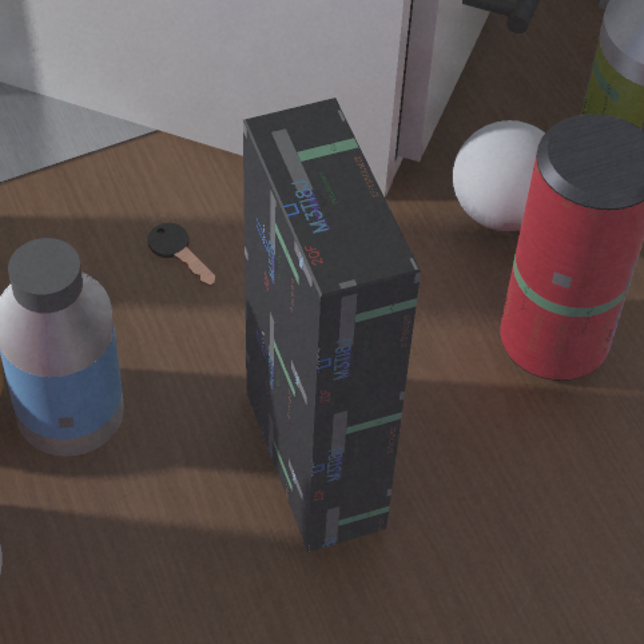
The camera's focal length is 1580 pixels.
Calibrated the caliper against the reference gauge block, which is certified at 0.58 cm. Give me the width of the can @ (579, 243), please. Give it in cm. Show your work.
Distance ≈ 68.7 cm
Edges: (520, 235), (636, 260)
Size in pixels = √((636 - 520)² + (260 - 235)²) = 119 px
Actual size = distance × size in pixels / focal length = 68.7 × 119 / 1580 = 5.2 cm
